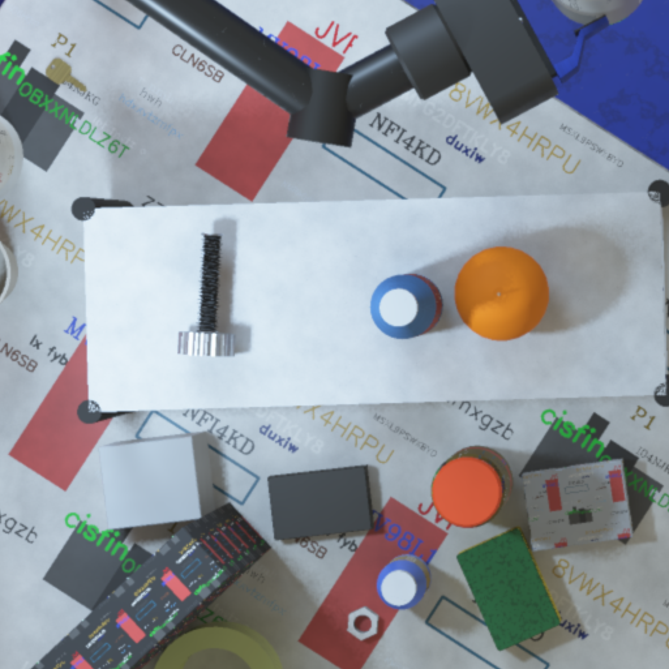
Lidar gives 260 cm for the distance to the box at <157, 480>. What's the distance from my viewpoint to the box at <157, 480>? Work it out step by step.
Distance = 260.0 cm (given)
There's nothing to calculate: the depth is 260.0 cm.
